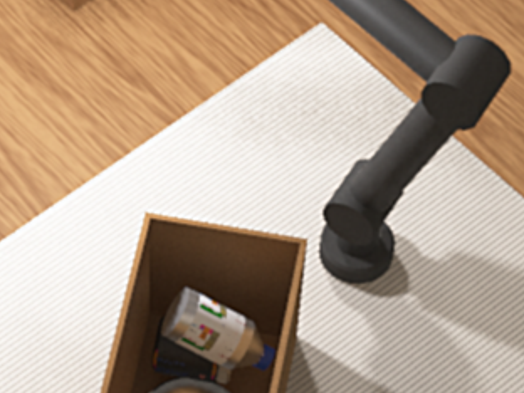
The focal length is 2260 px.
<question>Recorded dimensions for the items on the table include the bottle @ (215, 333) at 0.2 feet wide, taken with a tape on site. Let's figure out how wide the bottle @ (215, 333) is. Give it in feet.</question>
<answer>0.2 feet</answer>
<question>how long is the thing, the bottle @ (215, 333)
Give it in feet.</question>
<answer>around 0.4 feet</answer>
